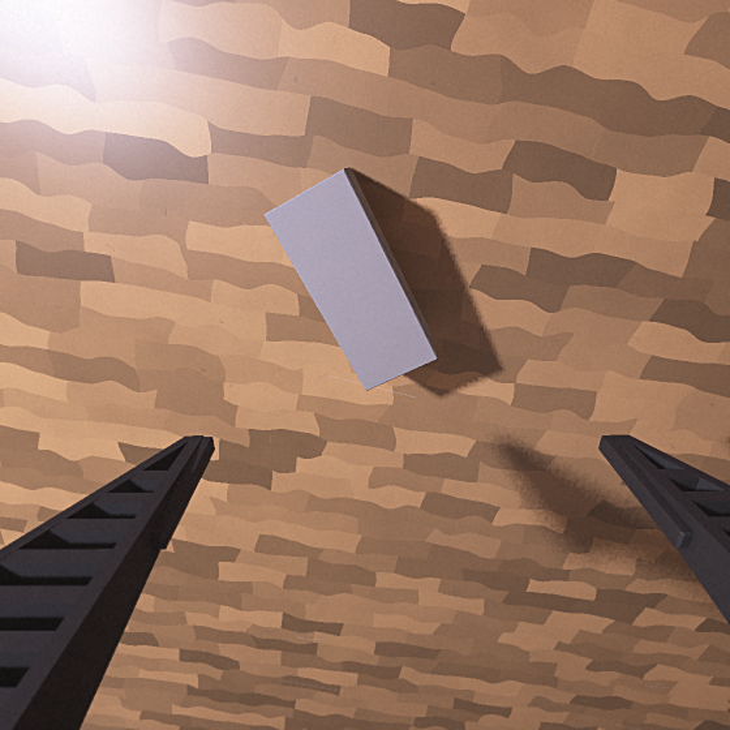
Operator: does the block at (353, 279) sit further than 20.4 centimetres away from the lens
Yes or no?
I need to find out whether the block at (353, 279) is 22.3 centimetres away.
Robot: no
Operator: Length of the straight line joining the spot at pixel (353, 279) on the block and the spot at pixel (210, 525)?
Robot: 18.6 centimetres
